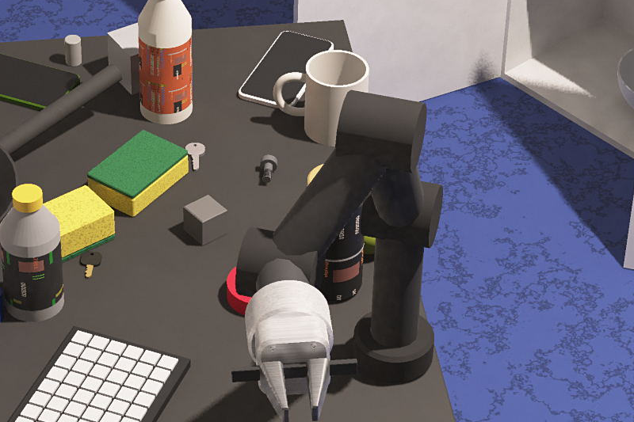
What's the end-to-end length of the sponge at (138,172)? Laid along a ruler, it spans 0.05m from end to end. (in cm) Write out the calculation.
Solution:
Actual size ≈ 5.0 cm (from the question)
No estimate is needed, so the answer is 5.0 cm.
